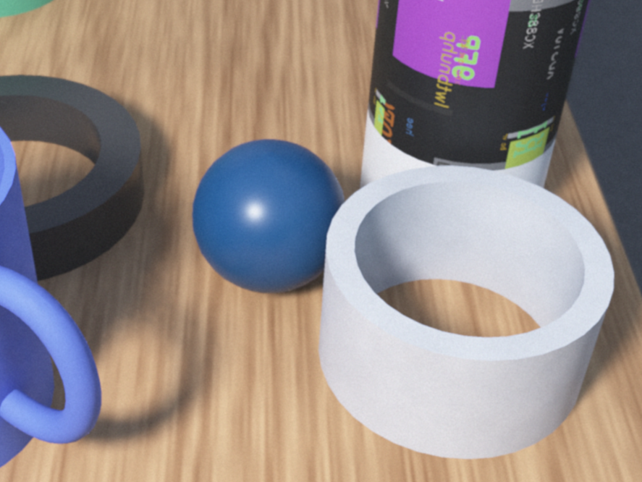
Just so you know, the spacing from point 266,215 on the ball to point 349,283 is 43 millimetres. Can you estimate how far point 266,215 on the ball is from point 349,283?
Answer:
43 millimetres
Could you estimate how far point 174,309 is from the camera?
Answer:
approximately 390 millimetres
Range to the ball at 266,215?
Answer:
approximately 360 millimetres
